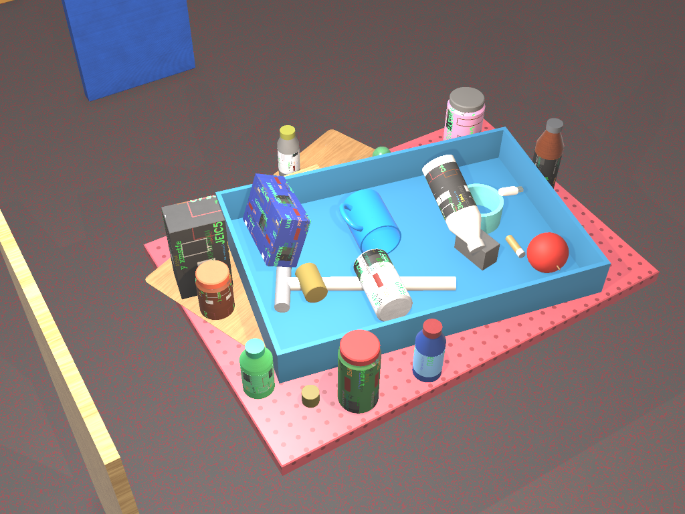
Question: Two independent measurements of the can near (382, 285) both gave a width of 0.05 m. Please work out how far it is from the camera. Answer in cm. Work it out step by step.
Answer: True size = 5.0 cm (as stated)
Opposite edges: (365, 293), (399, 276)
Size in pixels = √((399 − 365)² + (293 − 276)²) = 38 px
Focal length ≈ 880 px
Distance = focal length × true size ÷ size in pixels = 880 × 5.0 ÷ 38 = 115.8 cm
